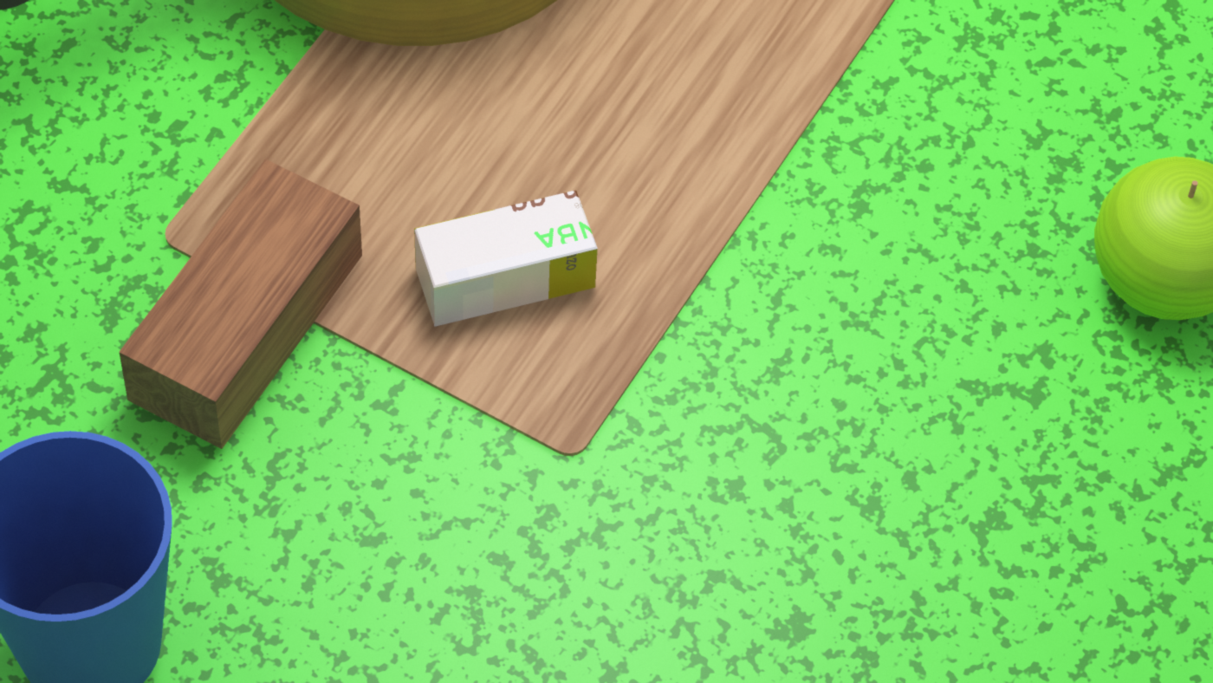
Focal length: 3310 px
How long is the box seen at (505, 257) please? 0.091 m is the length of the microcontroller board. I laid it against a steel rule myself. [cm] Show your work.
Distance ≈ 146.3 cm
Endpoints: (419, 278), (592, 236)
Span in the image = sqrt((592 - 419)^2 + (278 - 236)^2) = 178 px
Actual span = distance * span in the image / focal length = 146.3 * 178 / 3310 = 7.9 cm
